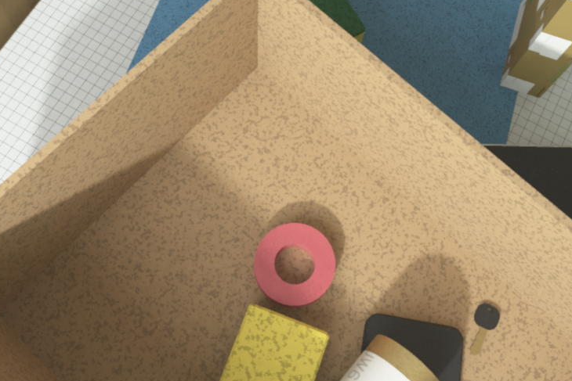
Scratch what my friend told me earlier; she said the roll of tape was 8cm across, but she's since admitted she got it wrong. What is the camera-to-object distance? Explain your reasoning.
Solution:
True span ≈ 6.3 cm
Edge pixels: (254, 265), (334, 265)
Span in the image = 334 - 254 = 80 px
Focal length ≈ 750 px
Depth = focal length * true span / span in the image = 750 * 6.3 / 80 = 59.1 cm
